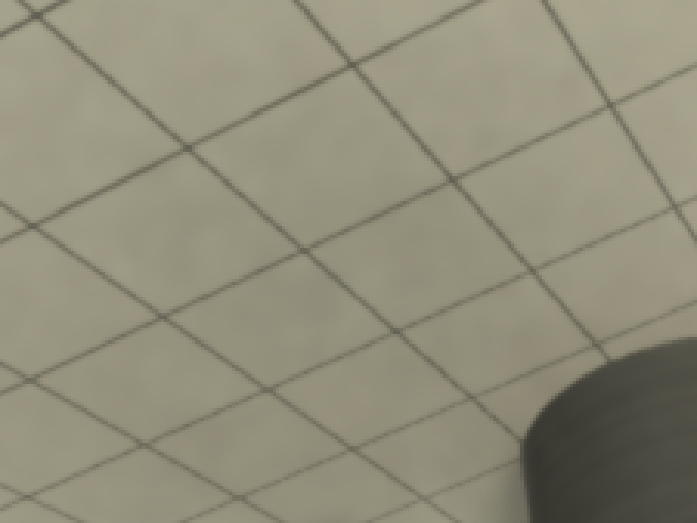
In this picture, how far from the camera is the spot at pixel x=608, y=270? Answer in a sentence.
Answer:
Measured from the camera, the spot at pixel x=608, y=270 is 0.107 meters away.
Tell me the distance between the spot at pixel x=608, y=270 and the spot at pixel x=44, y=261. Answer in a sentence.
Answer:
From the spot at pixel x=608, y=270 to the spot at pixel x=44, y=261 it is 0.054 meters.
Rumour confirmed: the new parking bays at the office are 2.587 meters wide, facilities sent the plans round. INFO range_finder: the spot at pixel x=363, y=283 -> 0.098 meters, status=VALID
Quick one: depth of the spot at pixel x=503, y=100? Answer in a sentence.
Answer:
The camera sees the spot at pixel x=503, y=100 at a depth of 0.081 meters.
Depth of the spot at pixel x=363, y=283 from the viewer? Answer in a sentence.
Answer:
The camera sees the spot at pixel x=363, y=283 at a depth of 0.098 meters.
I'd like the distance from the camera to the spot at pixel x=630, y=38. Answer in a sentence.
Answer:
In camera coordinates, the spot at pixel x=630, y=38 has a depth of 0.076 meters.
